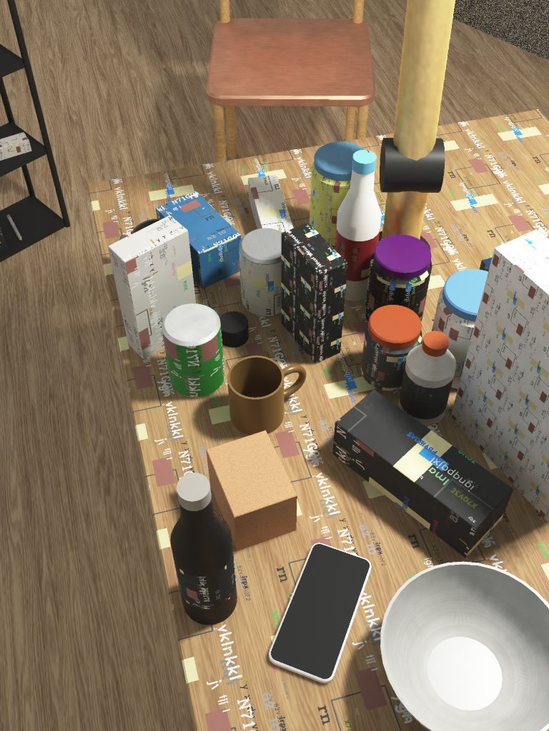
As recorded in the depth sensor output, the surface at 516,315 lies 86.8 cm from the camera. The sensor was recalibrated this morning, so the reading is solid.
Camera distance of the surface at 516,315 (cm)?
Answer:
That's given as 86.8 centimeters.
